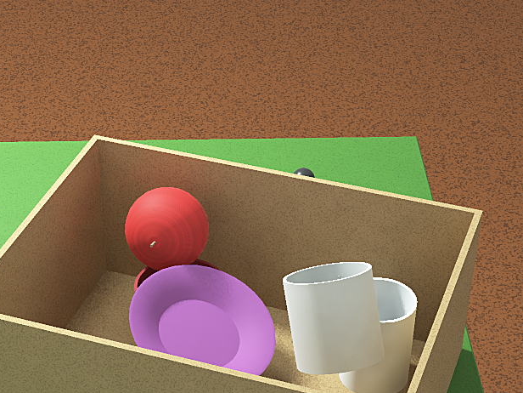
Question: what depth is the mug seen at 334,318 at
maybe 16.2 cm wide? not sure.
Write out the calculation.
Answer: Actual size ≈ 7.7 cm
Edges: (290, 325), (378, 311)
Size in pixels = √((378 - 290)² + (325 - 311)²) = 89 px
Focal length ≈ 1340 px
Distance = focal length · actual size / size in pixels = 1340 · 7.7 / 89 = 115.9 cm
